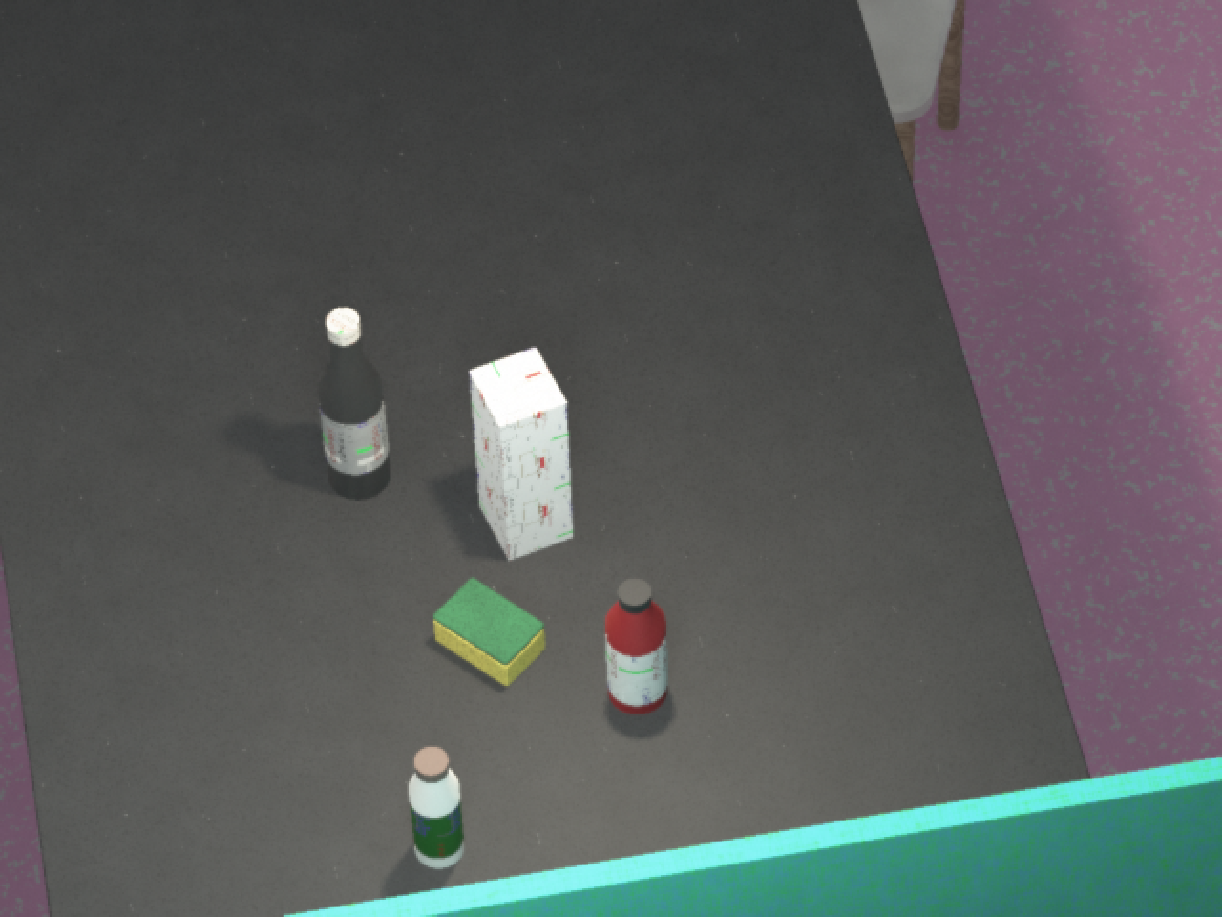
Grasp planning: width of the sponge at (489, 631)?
The sponge at (489, 631) measures 7 centimetres across.
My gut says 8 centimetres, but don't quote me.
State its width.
The width of the sponge at (489, 631) is 7 centimetres.
